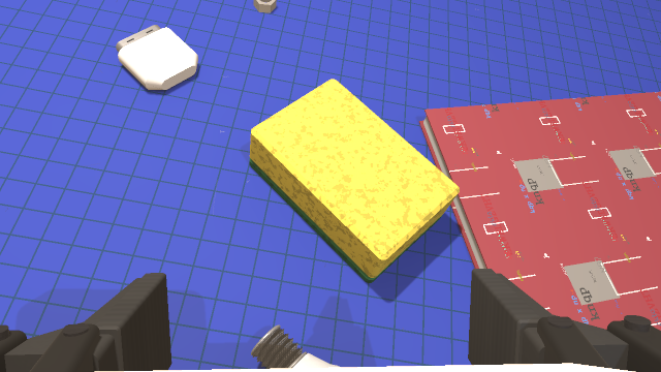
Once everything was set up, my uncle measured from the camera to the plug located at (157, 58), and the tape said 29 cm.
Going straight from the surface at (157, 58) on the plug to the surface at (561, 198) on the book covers 23.7 cm.
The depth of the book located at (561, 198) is 28.4 cm.
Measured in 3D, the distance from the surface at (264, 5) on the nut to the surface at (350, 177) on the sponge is 15.3 cm.
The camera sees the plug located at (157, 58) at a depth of 29 cm.
